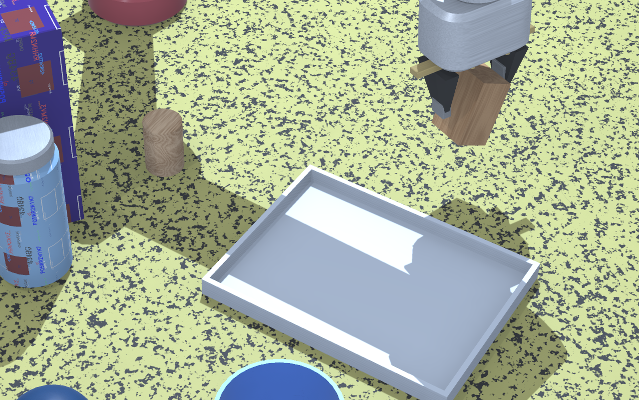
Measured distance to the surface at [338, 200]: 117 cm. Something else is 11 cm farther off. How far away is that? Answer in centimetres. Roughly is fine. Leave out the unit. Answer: 128
